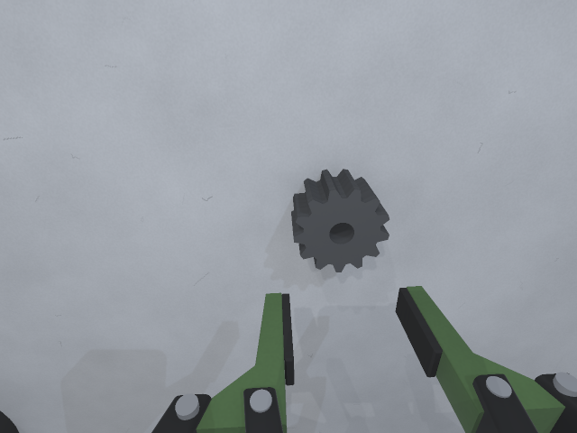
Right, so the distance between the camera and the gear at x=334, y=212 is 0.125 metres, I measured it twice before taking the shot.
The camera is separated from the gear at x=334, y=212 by 0.125 metres.
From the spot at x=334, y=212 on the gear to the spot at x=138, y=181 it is 0.09 metres.
